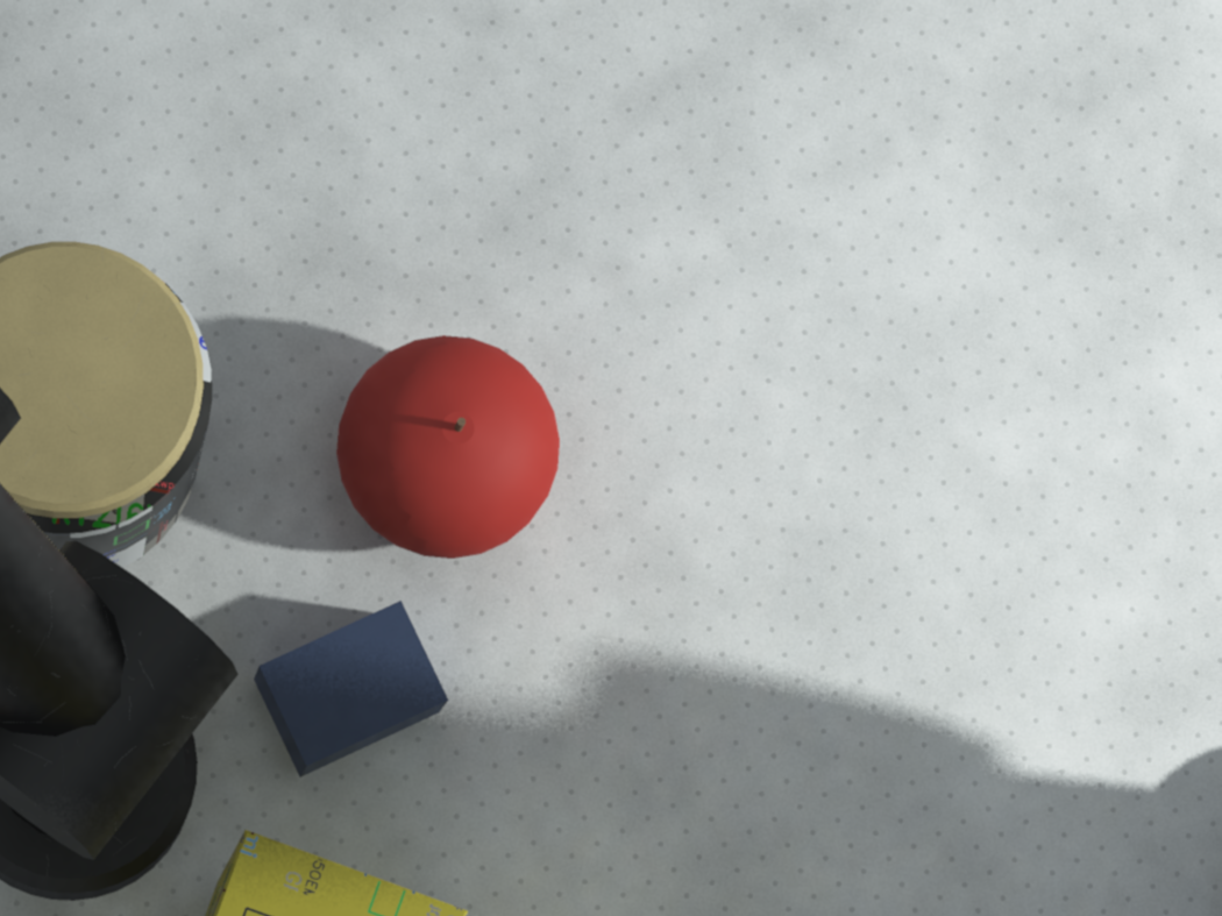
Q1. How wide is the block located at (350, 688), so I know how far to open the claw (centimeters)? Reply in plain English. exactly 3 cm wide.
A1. The answer is 3 cm.

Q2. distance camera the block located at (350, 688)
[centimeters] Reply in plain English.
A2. That's 115 cm.

